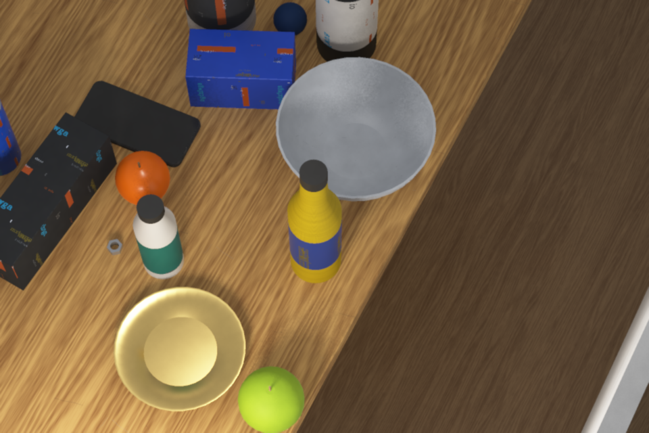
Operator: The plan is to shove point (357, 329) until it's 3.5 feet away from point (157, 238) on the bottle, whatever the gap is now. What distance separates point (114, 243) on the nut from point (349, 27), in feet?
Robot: around 1.3 feet
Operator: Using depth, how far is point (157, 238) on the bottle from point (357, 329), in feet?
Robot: around 2.7 feet
